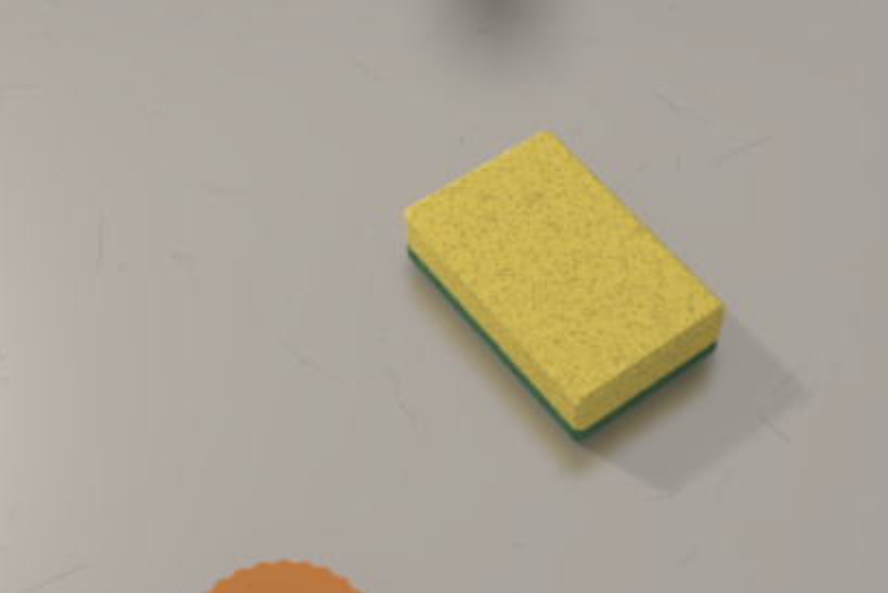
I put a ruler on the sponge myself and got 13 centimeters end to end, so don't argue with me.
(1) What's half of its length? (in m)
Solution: Going by the figure you gave, it's 0.065 meters.
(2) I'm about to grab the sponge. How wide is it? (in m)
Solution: The sponge measures 0.088 meters across.
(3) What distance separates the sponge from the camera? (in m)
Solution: The depth of the sponge is 0.642 meters.
